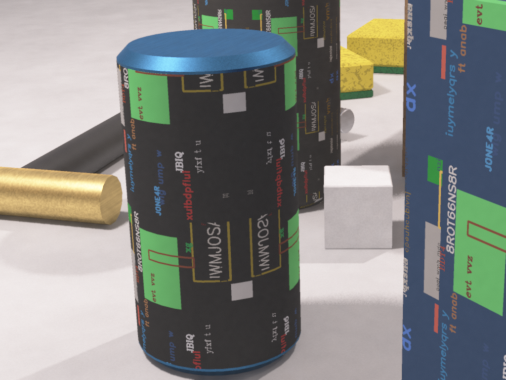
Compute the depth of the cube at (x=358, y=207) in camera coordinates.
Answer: 48.6 centimetres
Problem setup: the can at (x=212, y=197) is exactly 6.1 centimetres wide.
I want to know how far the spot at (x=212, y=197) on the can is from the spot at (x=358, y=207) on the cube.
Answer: 14.3 centimetres
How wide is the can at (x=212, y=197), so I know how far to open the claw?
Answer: 6.1 centimetres
